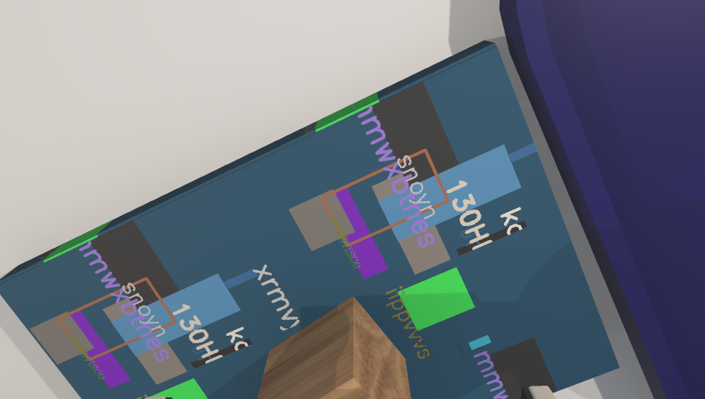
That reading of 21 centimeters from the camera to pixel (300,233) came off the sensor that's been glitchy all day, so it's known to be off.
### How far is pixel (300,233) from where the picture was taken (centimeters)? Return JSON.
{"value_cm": 19.2}

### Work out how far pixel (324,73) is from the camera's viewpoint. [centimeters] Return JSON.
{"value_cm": 19}

